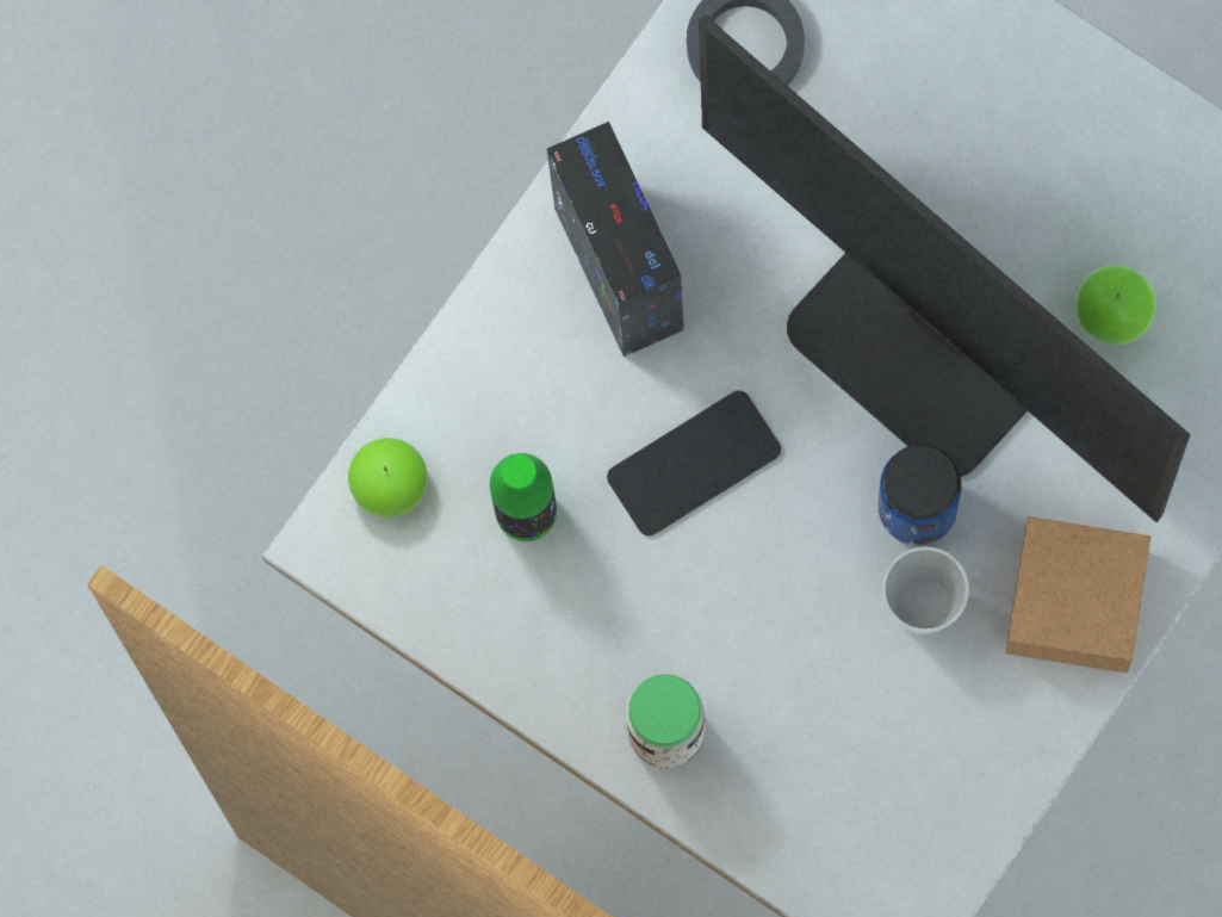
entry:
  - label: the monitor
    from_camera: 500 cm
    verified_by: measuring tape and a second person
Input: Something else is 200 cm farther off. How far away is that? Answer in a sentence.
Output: That would be 700 cm.
